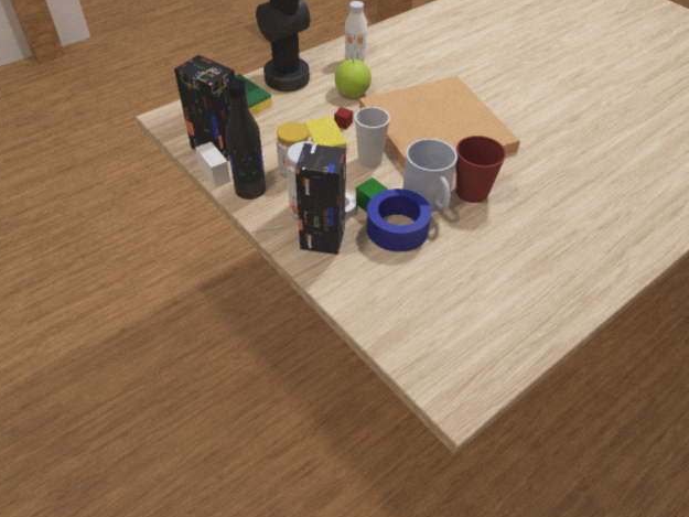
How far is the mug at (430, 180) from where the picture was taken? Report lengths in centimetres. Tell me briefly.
That's 111.9 cm.
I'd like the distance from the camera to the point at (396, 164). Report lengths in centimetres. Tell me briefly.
It's about 126.9 cm away.
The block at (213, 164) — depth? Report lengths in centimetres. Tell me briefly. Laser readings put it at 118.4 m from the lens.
About 118.4 cm, going by the photo. Is 118.4 m a typo?
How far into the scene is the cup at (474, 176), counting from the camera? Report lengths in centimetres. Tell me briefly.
That's 113.8 cm.
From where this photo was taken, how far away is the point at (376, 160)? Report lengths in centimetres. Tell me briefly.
It's about 124.6 cm away.
